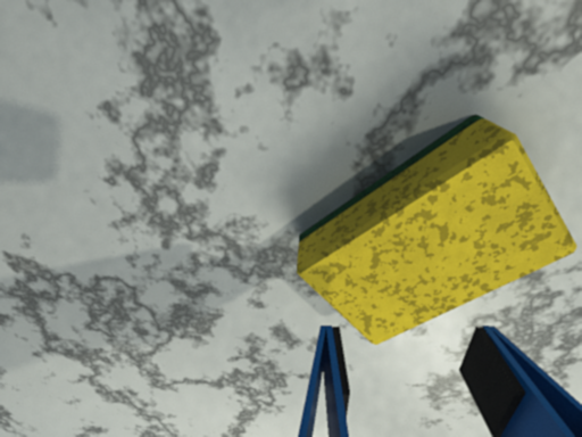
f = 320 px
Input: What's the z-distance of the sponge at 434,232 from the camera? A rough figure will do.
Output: 12cm
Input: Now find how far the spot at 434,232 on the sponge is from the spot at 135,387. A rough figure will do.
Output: 24cm
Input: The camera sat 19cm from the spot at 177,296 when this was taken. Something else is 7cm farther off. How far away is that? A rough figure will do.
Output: 26cm
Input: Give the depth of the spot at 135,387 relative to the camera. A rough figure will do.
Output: 24cm
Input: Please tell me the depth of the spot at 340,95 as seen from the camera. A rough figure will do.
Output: 13cm
